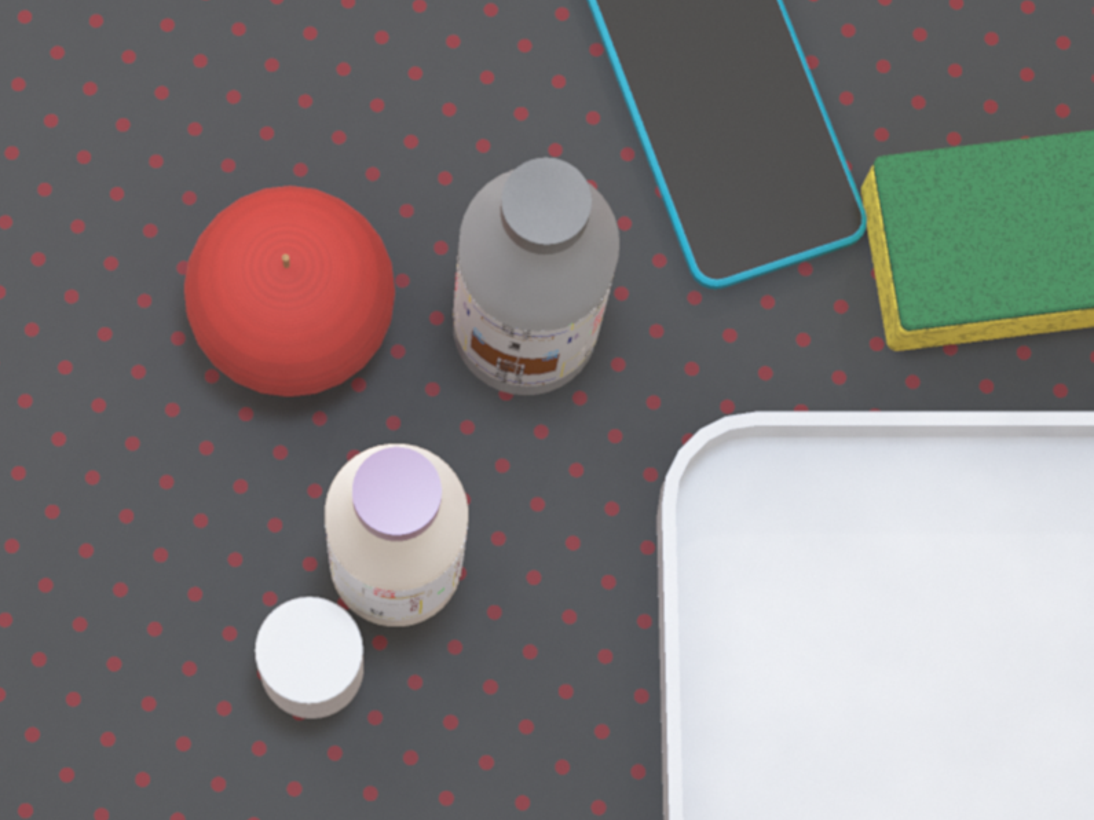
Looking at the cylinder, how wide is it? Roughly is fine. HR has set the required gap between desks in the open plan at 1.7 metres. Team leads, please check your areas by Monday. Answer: around 0.04 metres
